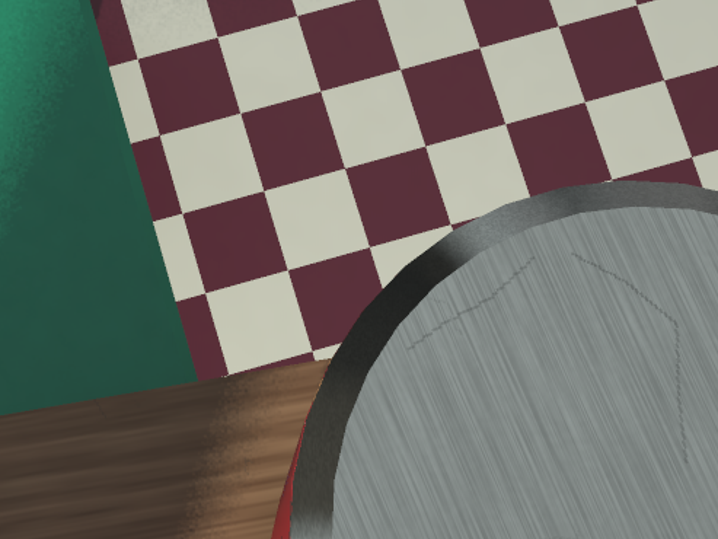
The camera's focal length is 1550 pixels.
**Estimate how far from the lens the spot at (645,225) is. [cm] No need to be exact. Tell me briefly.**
Roughly 16 centimeters from the viewpoint.

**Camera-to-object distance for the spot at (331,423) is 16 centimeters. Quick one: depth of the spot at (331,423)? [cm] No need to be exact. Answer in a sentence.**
That's given as 16 centimeters.

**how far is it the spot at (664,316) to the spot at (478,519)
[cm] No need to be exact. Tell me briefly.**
3 centimeters

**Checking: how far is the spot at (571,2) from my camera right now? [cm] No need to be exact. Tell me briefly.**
Depth: 116 centimeters.

